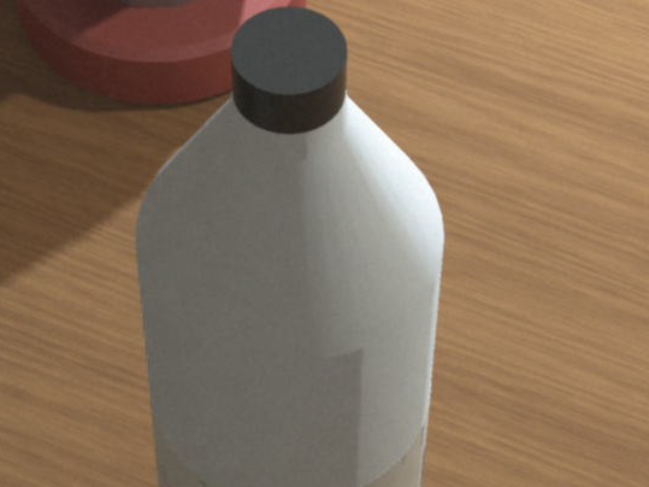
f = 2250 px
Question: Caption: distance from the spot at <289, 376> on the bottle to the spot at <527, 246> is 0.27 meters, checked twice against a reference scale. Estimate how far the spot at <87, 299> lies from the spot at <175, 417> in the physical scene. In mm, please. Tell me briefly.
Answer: I get 208 mm.

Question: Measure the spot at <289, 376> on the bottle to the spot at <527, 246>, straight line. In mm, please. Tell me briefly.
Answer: From what you told me, 270 mm.

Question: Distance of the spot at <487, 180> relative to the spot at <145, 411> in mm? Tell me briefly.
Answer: Straight line: 151 mm.

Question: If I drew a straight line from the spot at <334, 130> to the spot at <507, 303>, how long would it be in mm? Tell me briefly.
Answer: It comes to 280 mm.

